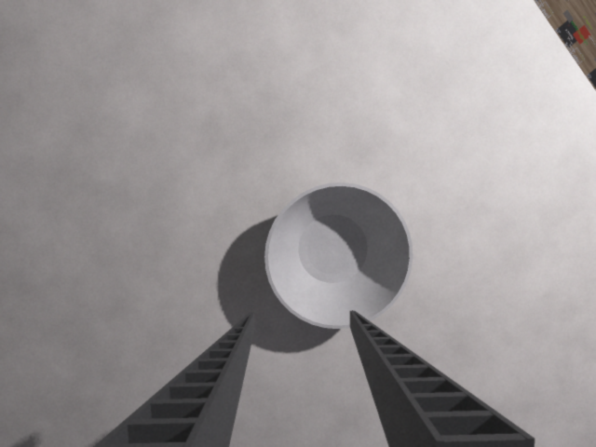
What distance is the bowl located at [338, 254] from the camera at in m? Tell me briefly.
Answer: About 0.303 m.
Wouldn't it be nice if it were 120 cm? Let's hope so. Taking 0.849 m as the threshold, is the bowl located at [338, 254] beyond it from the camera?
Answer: No.
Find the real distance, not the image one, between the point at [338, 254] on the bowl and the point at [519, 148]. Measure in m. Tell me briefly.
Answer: About 0.208 m, straight-line.
